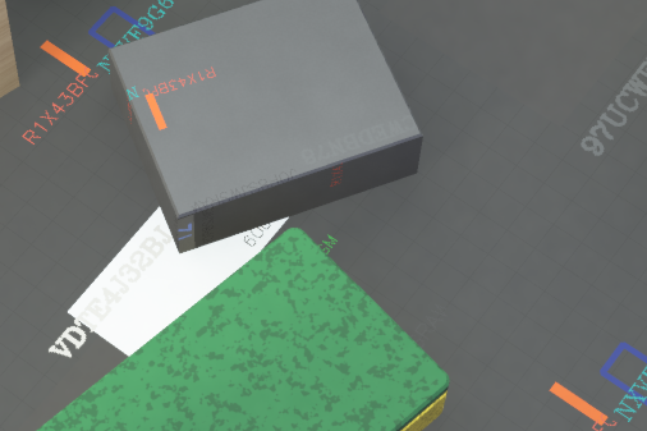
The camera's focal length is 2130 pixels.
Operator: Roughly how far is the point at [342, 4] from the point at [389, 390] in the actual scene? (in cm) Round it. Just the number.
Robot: 14
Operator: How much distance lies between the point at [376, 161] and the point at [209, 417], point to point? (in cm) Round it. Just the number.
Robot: 11
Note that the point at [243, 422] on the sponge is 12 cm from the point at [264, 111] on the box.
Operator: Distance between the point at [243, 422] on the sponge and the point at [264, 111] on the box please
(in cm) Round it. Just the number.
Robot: 12
